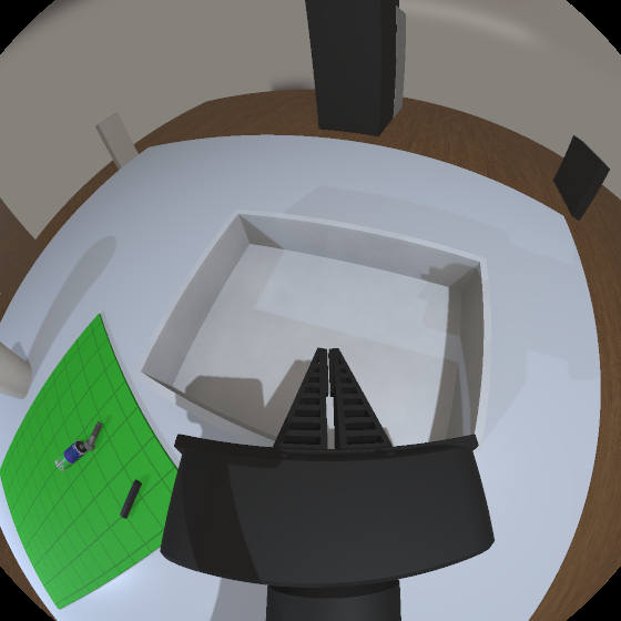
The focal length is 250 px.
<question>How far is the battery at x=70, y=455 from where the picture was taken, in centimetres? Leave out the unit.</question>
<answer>12.5</answer>
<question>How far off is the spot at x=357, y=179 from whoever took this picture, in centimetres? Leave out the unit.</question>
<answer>28.4</answer>
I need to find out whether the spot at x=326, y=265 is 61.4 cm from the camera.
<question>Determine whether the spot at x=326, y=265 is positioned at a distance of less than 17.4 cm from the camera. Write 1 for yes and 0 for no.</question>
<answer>0</answer>
